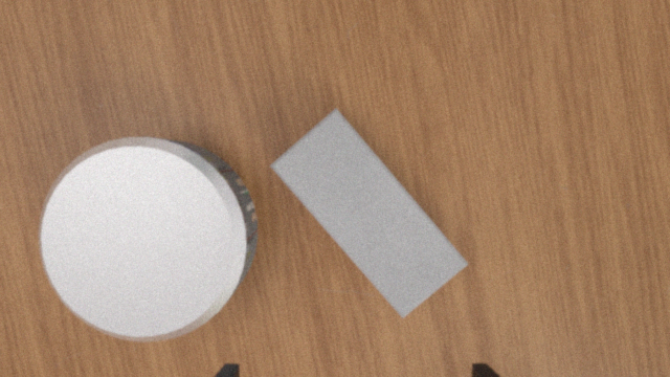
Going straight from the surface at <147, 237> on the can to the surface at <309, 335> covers 91 mm.
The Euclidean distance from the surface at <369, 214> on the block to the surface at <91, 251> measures 114 mm.
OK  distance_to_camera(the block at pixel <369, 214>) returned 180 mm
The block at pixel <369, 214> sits 180 mm from the camera.
